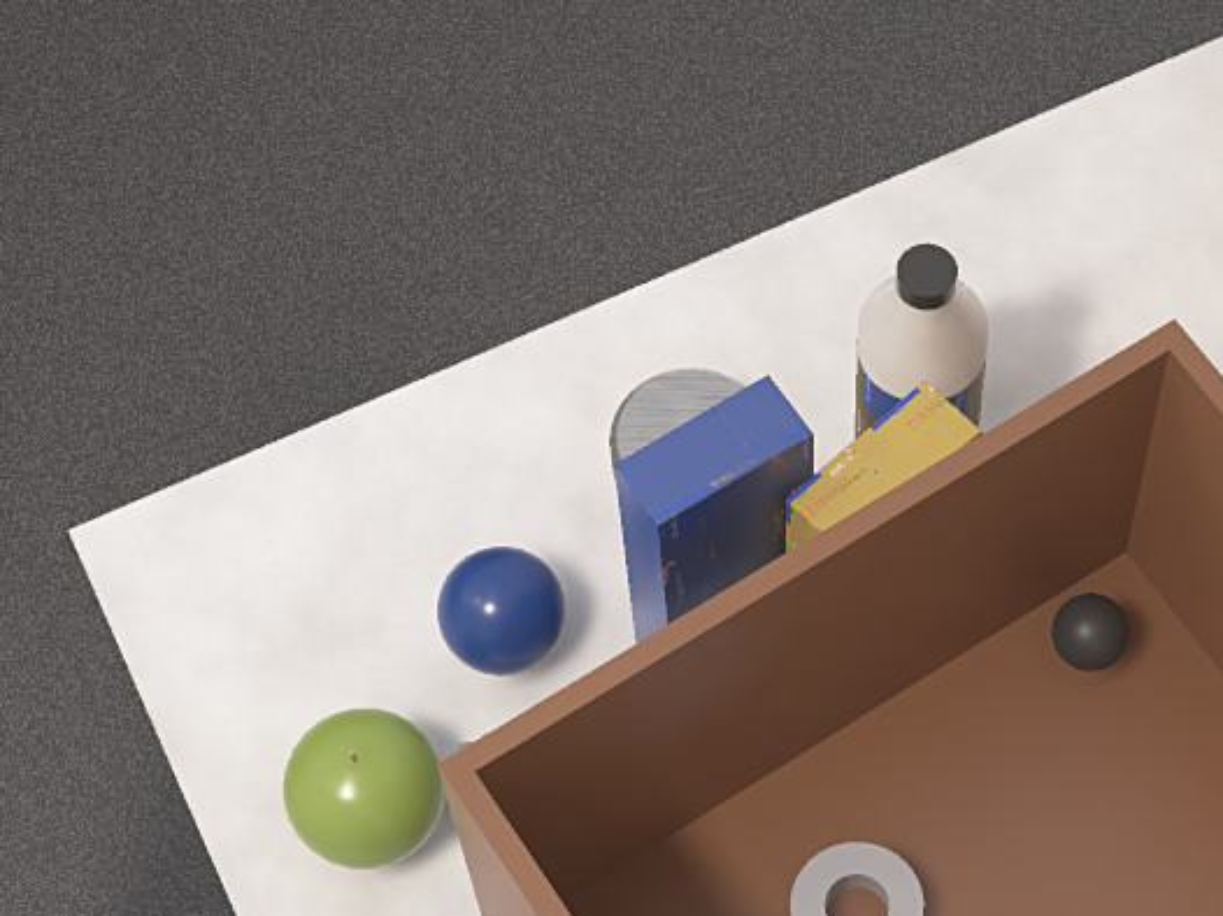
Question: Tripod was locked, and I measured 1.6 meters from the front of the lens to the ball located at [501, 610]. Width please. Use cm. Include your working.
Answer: Depth = 160.0 cm, as given
Opposite edges: (438, 611), (566, 611)
Span in pixels = 566 − 438 = 128 px
Focal length ≈ 3100 px
Actual span = depth × span in pixels / focal length = 160.0 × 128 / 3100 = 6.6 cm
